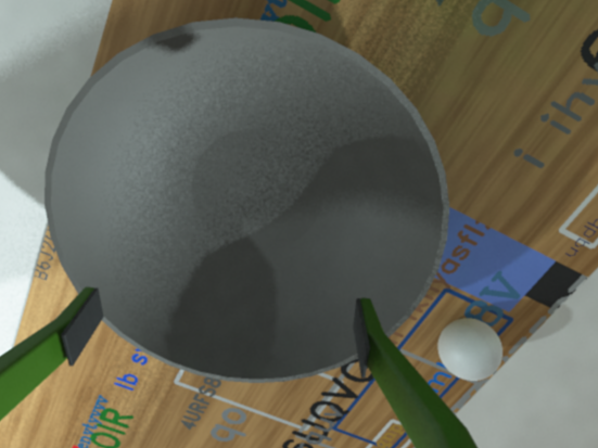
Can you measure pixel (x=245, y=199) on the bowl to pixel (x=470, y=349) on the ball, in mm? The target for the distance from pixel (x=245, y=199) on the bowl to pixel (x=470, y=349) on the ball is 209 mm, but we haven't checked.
Approx. 167 mm
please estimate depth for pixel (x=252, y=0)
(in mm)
Approx. 221 mm
